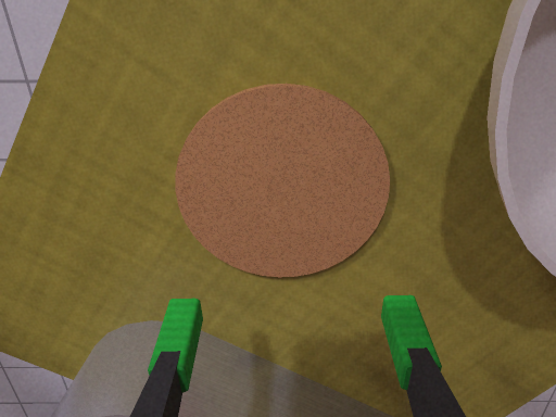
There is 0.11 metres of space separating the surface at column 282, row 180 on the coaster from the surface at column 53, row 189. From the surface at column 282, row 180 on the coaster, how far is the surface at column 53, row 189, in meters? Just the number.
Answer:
0.11
